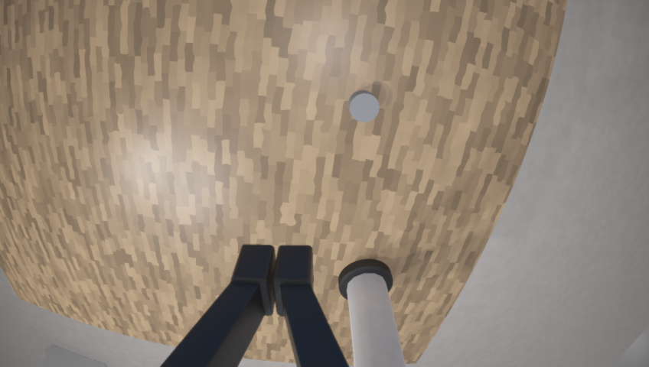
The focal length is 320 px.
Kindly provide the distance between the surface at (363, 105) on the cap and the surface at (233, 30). Approximately 17.6 cm.
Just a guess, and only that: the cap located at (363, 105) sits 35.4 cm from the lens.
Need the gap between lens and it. Approximately 36.3 cm.
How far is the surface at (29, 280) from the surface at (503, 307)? Approximately 213.2 cm.
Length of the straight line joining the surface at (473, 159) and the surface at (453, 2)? Approximately 21.5 cm.
